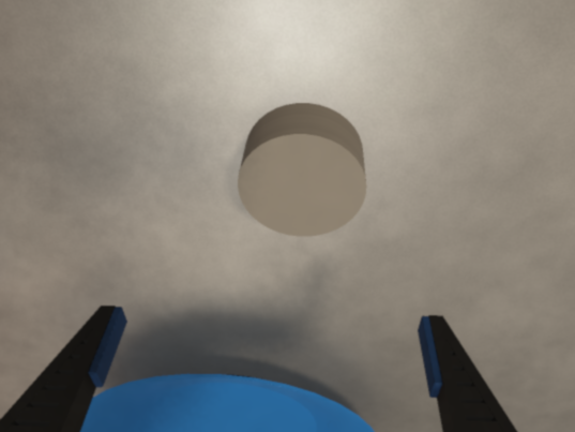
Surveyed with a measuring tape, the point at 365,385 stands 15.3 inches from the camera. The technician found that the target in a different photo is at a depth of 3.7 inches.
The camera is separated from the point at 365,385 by 15.3 inches.
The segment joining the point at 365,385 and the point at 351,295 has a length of 4.6 inches.
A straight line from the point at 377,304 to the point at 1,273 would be 9.8 inches long.
